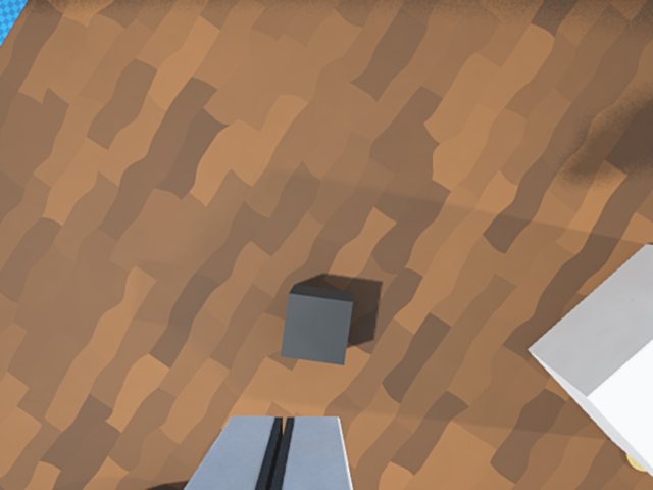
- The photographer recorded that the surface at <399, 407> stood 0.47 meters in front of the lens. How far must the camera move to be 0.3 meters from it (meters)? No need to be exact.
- 0.17 meters
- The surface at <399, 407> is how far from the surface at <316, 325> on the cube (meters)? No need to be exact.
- 0.11 meters
